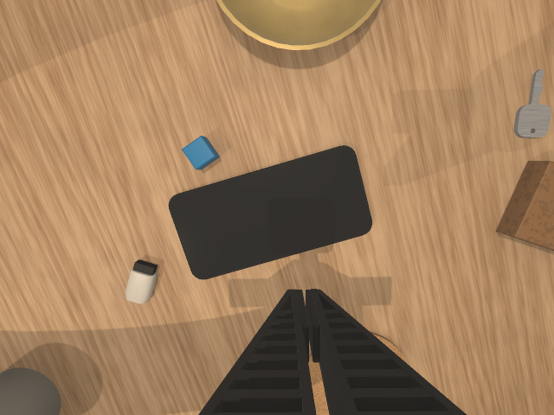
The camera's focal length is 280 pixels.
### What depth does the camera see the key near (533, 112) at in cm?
approx. 22.4cm

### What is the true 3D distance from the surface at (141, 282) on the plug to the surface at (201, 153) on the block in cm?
approx. 12cm

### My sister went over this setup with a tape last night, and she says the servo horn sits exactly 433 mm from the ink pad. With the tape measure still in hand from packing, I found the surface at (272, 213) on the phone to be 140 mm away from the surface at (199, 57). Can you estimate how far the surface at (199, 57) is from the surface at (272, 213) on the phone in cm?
14cm

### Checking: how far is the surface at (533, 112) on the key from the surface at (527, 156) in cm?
approx. 3.6cm

